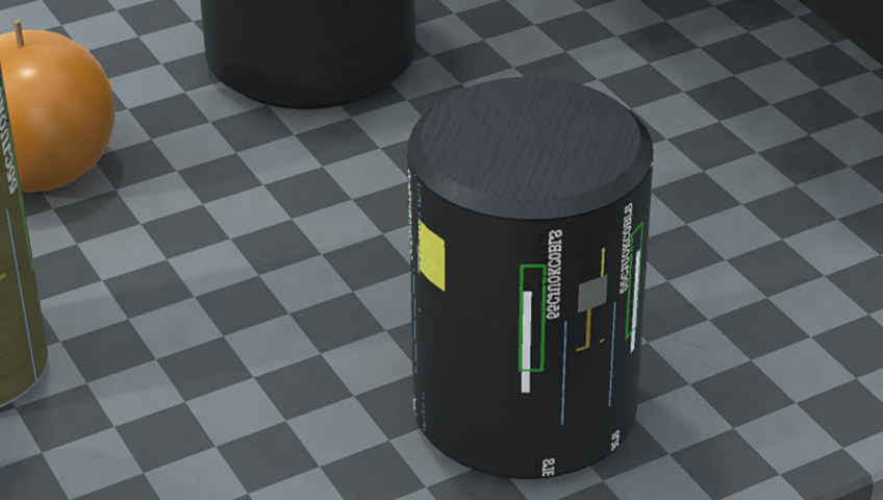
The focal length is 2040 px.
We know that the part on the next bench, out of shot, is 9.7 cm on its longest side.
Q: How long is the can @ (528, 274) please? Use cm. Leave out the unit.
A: 12.6
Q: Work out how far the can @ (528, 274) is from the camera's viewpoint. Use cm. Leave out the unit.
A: 59.6
